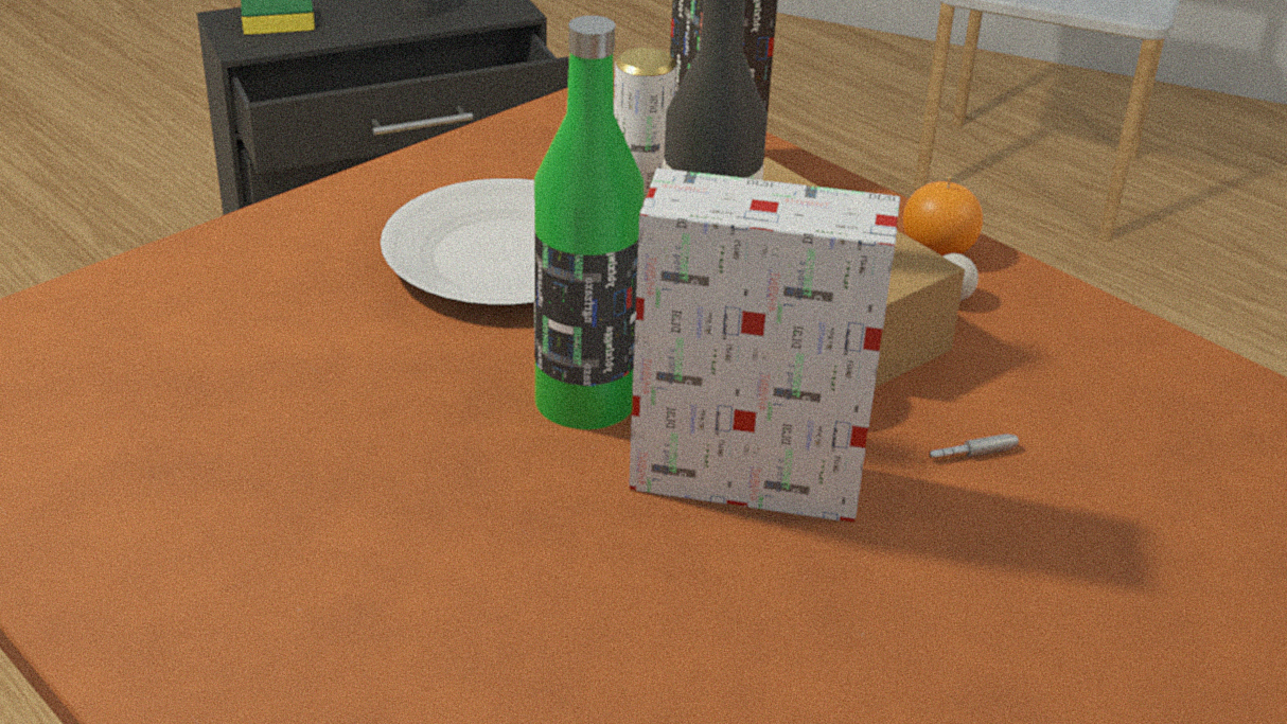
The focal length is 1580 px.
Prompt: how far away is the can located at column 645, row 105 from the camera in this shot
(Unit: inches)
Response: It's about 54.3 inches away.

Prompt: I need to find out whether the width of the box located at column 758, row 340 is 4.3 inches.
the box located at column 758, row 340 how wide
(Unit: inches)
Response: Just about 6.2 inches.

